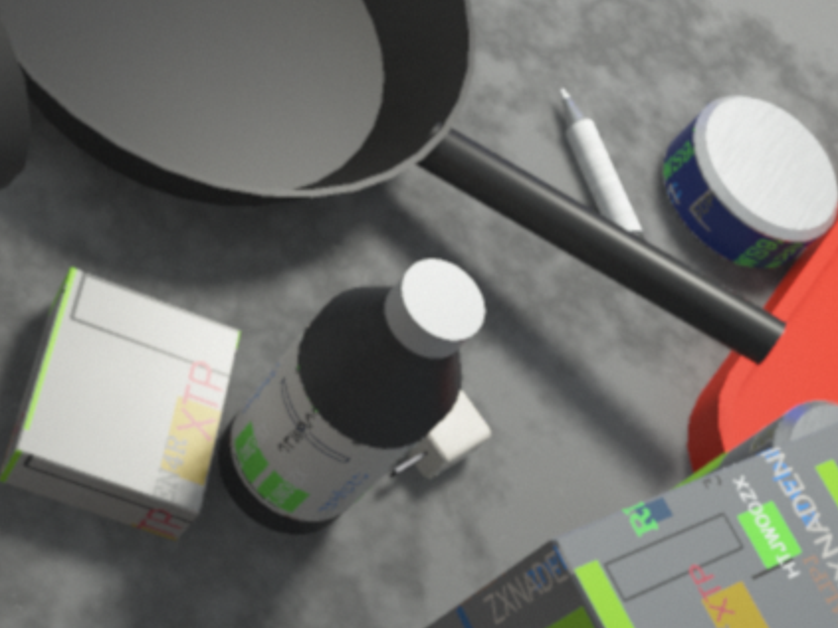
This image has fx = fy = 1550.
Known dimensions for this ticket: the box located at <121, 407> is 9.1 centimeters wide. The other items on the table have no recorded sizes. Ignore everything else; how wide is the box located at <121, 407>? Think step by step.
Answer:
Actual size ≈ 9.1 cm (from the question)
Answer: 9.1 cm
